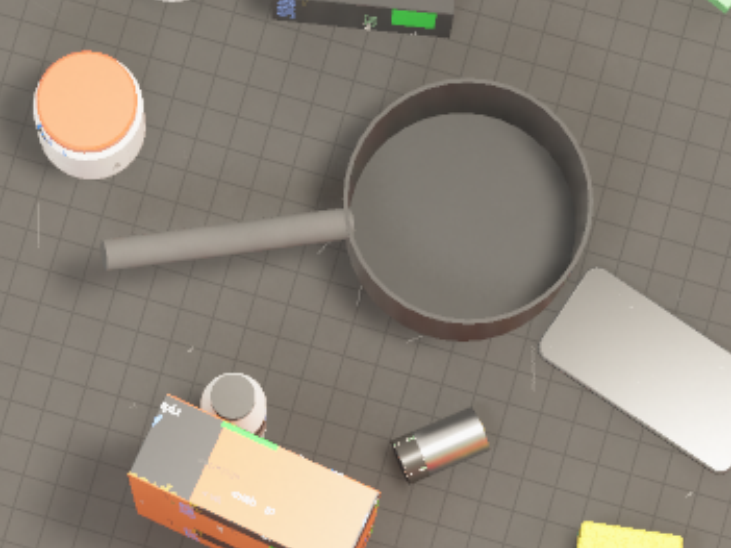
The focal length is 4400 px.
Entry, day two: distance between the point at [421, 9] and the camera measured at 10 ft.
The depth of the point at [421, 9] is 10 ft.
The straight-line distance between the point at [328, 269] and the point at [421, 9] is 0.6 ft.
